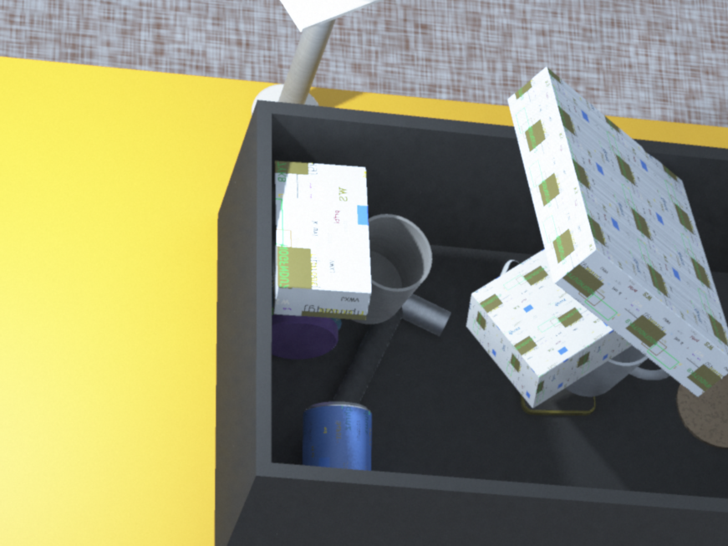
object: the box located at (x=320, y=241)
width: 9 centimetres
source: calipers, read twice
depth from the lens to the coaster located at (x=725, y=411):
343 centimetres
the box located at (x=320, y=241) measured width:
9 centimetres
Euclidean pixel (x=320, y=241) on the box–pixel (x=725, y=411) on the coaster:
50 centimetres
